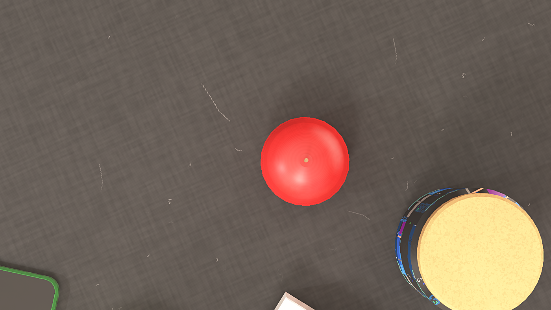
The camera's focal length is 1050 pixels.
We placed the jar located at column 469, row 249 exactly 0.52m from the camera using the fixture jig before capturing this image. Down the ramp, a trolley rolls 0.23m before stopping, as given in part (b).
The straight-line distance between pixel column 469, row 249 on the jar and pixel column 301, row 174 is 0.1m.
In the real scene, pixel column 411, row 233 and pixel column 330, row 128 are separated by 0.08m, point to point.
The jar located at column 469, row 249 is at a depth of 0.52m.
